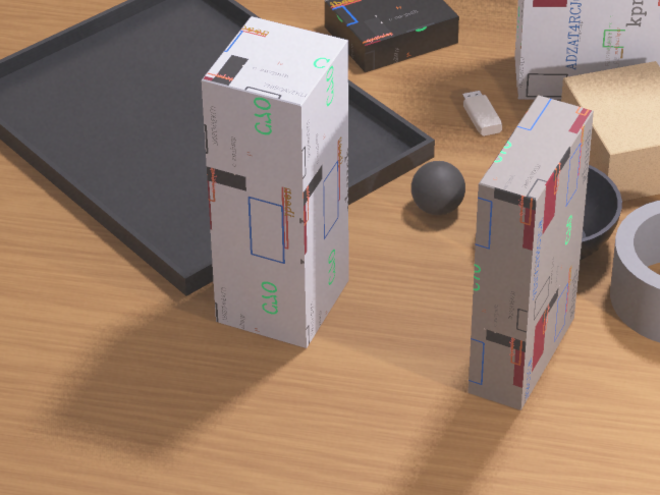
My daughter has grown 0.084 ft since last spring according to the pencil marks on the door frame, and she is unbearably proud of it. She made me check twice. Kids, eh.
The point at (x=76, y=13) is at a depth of 6 ft.
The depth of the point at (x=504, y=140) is 5 ft.
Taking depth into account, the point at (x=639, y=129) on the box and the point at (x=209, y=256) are 1 ft apart.
